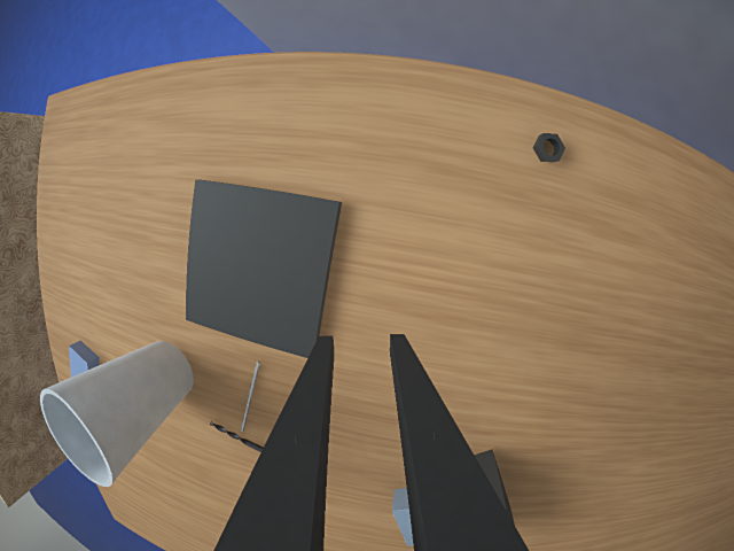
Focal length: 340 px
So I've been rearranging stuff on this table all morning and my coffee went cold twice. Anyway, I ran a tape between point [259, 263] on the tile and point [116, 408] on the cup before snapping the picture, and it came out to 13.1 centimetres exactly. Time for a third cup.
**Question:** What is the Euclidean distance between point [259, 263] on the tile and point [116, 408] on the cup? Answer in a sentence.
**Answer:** As the crow flies, point [259, 263] on the tile to point [116, 408] on the cup is 13.1 centimetres.

